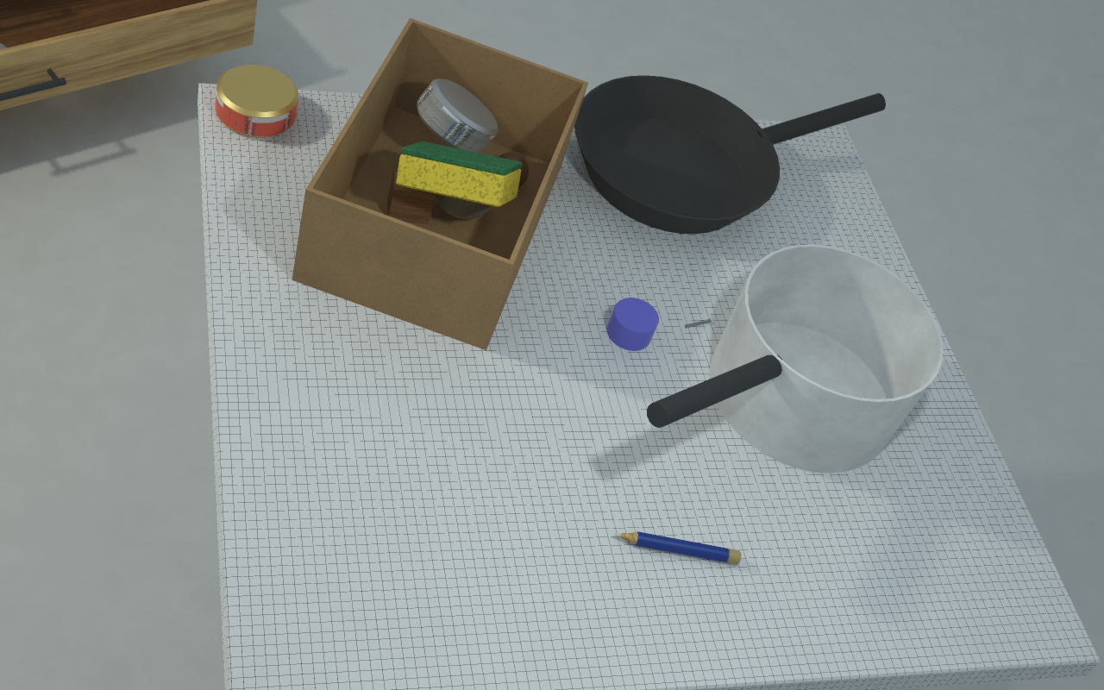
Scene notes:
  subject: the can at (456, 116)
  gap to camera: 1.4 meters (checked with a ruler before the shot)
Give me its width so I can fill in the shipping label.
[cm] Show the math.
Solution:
Distance: about 140.0 cm (your figure)
Edges: (424, 91), (489, 142)
Apparent size = sqrt((489 - 424)^2 + (142 - 91)^2) = 83 px
Focal length: about 1410 px
Actual size = distance * apparent size / focal length = 140.0 * 83 / 1410 = 8.2 cm
